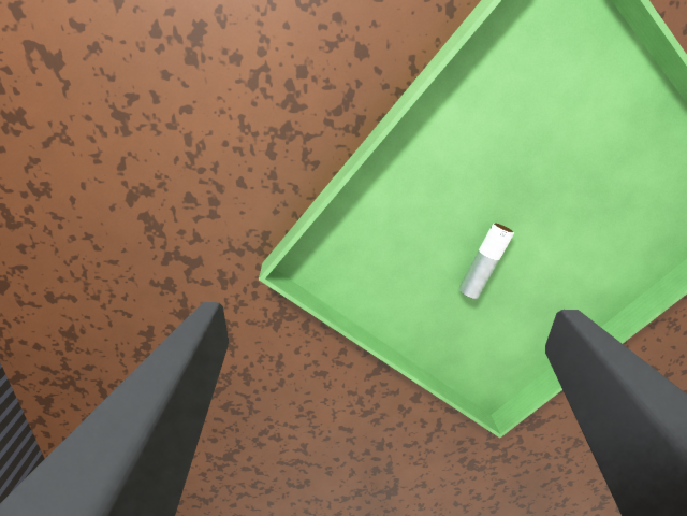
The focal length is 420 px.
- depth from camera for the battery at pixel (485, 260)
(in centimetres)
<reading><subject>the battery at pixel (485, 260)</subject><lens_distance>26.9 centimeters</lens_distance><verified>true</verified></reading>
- Using the given value, 26.9 centimetres.
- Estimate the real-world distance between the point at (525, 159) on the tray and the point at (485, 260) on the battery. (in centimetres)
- 6.6 centimetres
